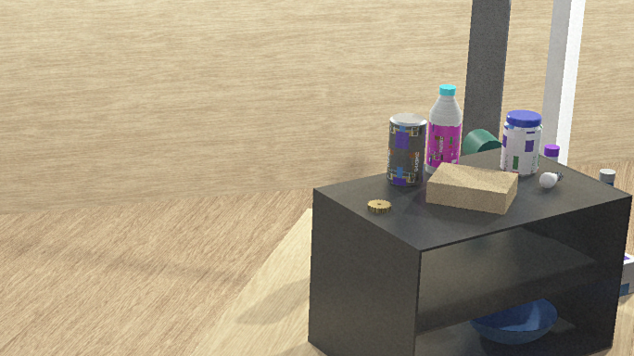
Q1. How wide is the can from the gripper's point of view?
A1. 0.06 m

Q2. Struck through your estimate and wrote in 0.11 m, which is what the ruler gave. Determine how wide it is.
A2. 0.11 m

